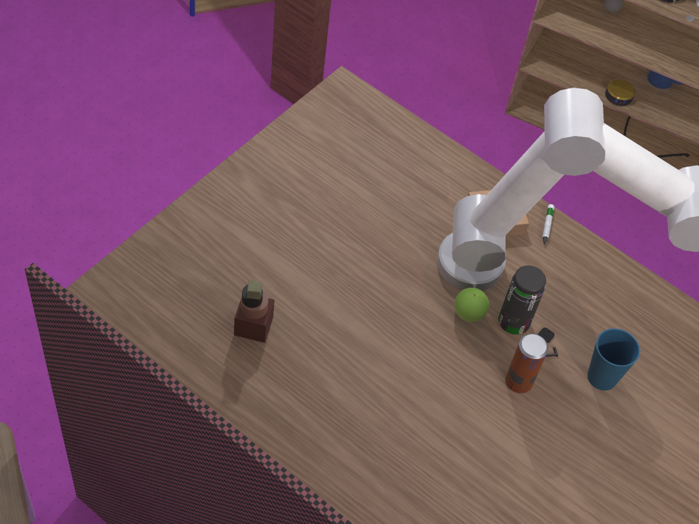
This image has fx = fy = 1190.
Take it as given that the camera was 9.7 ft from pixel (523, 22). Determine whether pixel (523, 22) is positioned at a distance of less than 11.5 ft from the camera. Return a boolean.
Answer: true
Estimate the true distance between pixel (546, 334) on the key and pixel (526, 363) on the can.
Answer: Straight line: 0.4 ft.
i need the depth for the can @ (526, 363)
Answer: That's 5.1 ft.
